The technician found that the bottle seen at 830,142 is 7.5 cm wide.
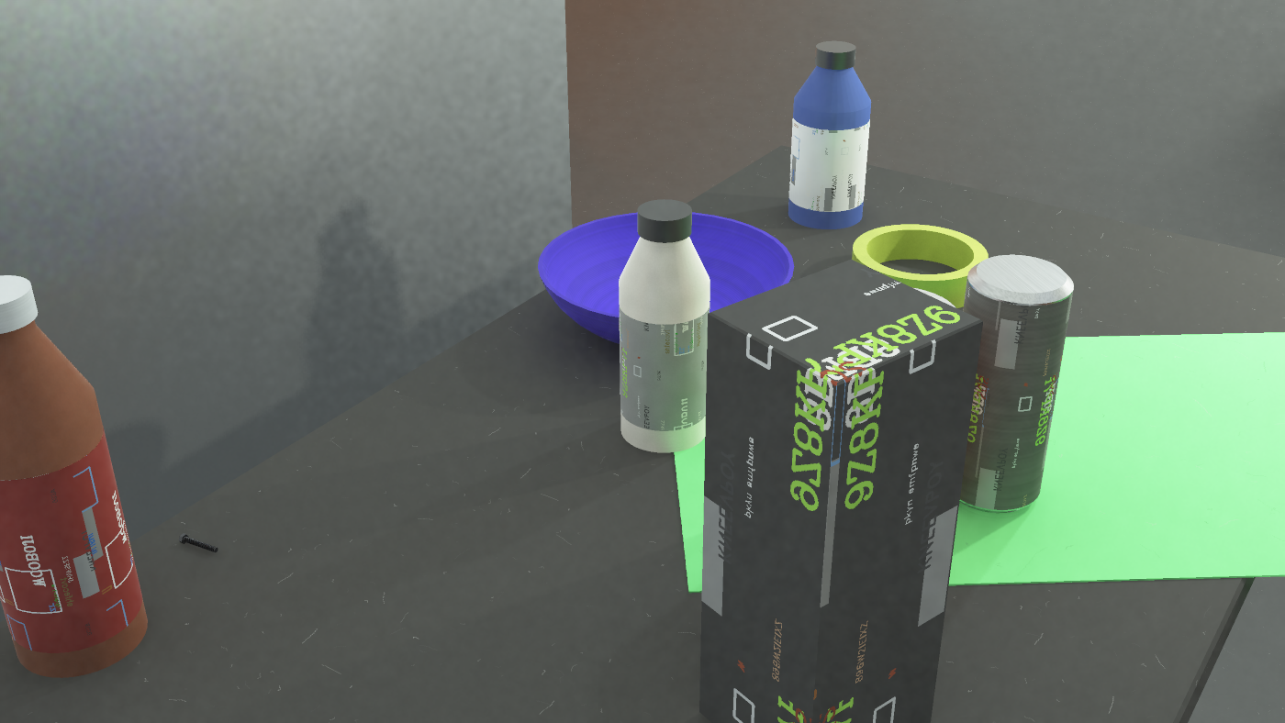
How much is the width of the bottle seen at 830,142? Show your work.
Actual span = 7.5 cm (your figure)
Answer: 7.5 cm
